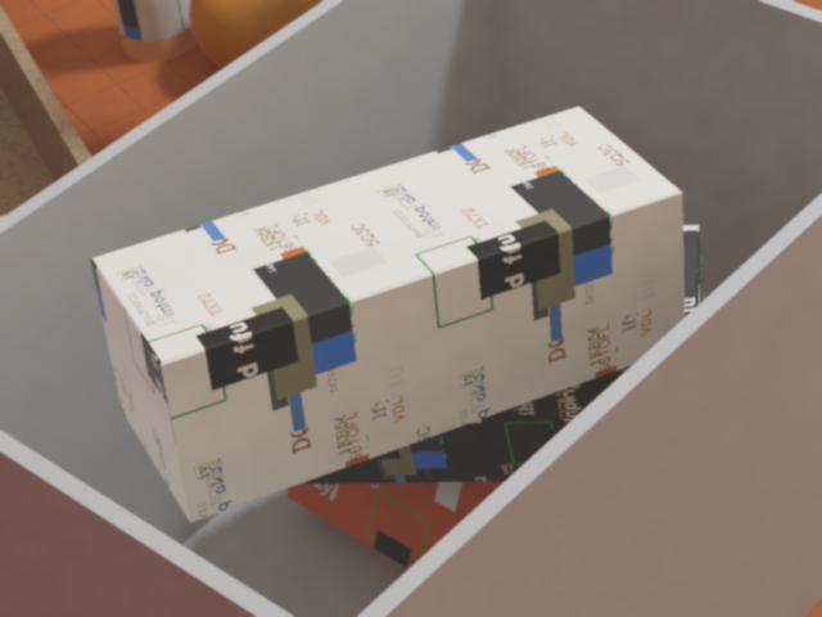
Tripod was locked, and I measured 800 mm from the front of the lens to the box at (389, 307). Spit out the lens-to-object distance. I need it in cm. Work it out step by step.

Distance ~ 80.0 cm (your figure)
So the depth is 80.0 cm.
